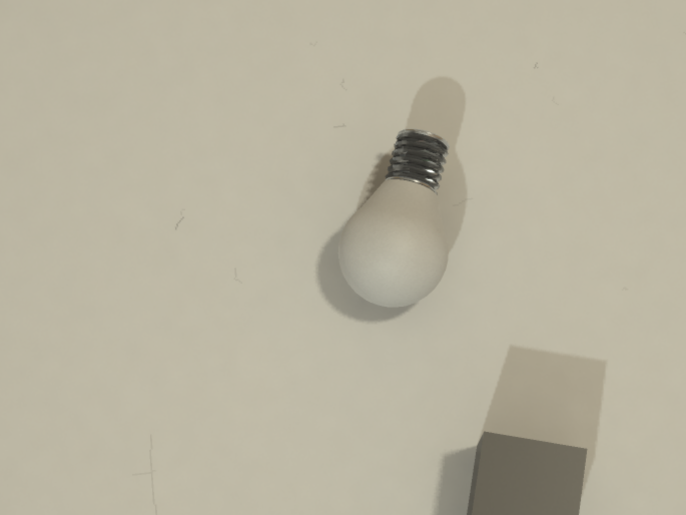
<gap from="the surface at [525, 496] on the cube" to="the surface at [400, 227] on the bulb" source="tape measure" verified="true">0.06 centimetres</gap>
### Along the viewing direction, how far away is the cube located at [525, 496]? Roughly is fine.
Approximately 39 centimetres

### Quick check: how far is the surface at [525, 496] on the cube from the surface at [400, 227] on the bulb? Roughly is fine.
About 8 centimetres, going by the photo. Is 0.06 centimetres a typo?

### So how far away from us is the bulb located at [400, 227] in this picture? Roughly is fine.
Approximately 41 centimetres

